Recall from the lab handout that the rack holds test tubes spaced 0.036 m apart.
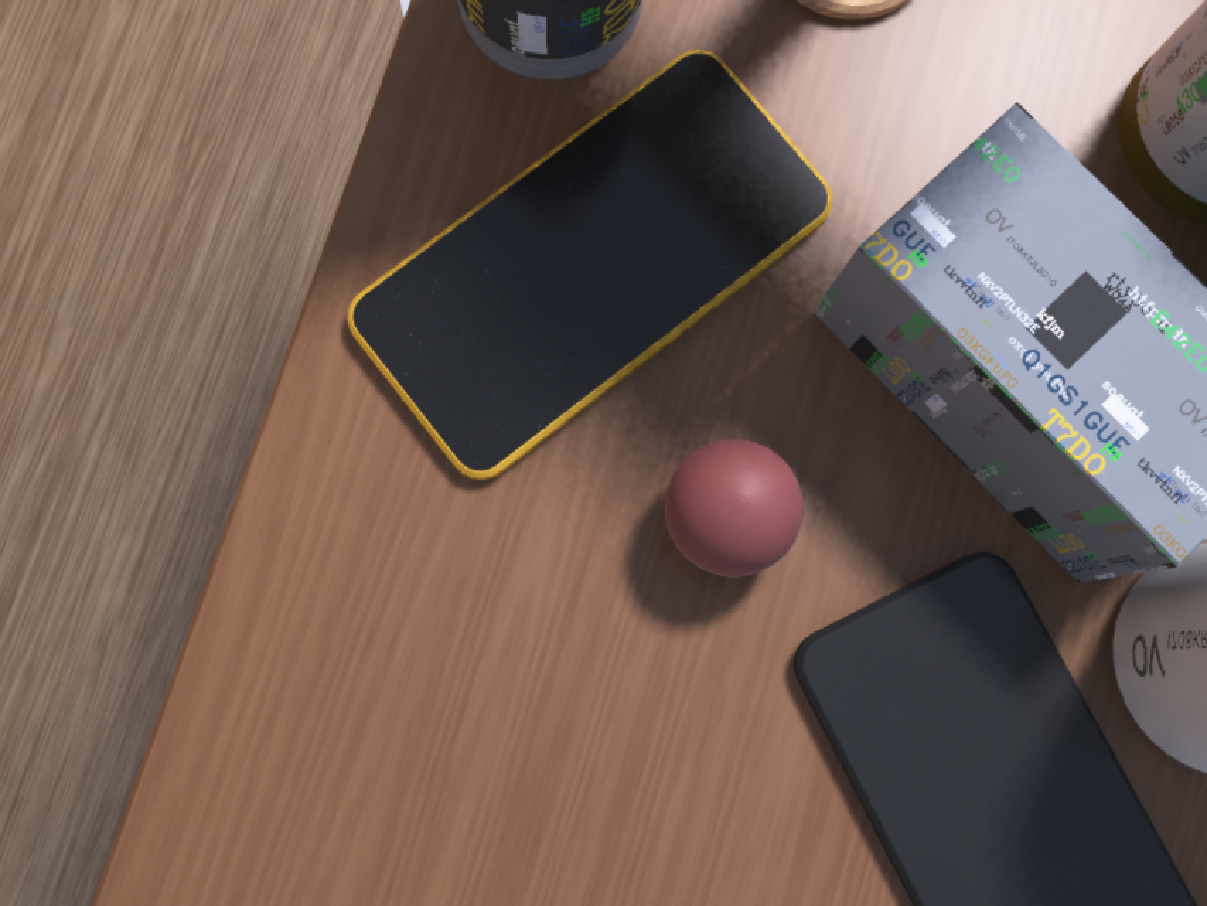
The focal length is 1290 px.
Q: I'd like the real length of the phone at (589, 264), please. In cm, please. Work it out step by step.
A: Depth ≈ 42.9 cm
Opposite edges: (404, 403), (772, 119)
Size in the image = √((772 − 404)² + (403 − 119)²) = 465 px
Actual size = depth × size in the image / focal length = 42.9 × 465 / 1290 = 15.5 cm
